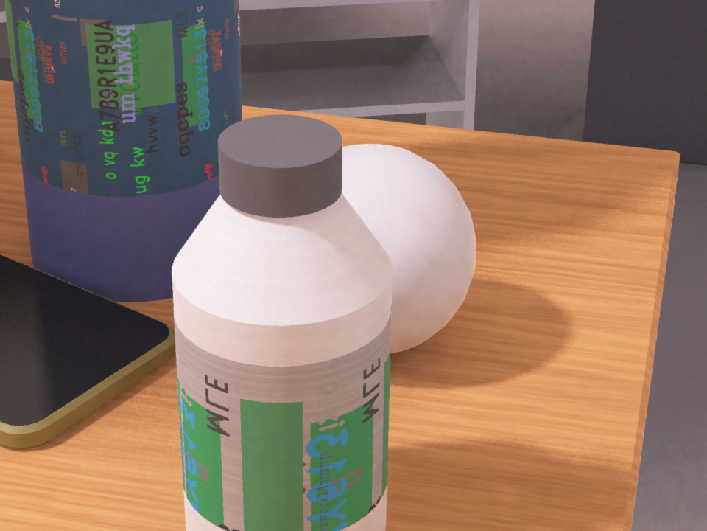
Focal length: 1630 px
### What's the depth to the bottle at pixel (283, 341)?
387mm

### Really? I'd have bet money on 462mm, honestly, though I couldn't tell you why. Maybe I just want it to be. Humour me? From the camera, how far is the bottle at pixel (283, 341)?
387mm

